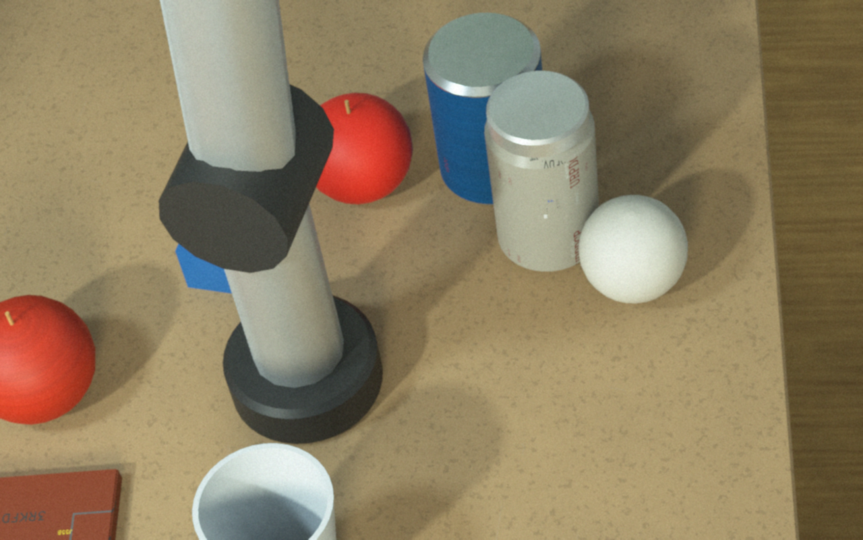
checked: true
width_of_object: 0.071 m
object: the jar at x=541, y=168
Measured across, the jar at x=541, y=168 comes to 0.071 m.
